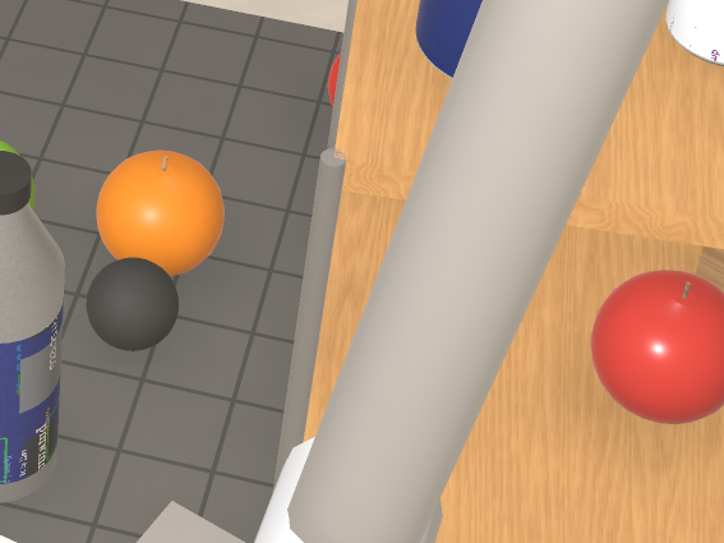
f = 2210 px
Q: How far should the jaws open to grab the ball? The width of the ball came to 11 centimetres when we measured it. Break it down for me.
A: True size ≈ 11.0 cm (your figure)
Answer: 11.0 cm
